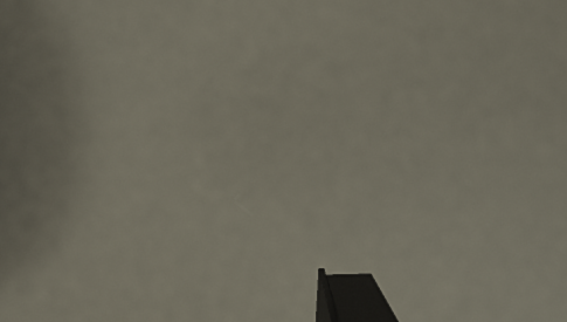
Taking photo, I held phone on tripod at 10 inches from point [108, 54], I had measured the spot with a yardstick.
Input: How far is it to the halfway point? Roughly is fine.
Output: 5 inches
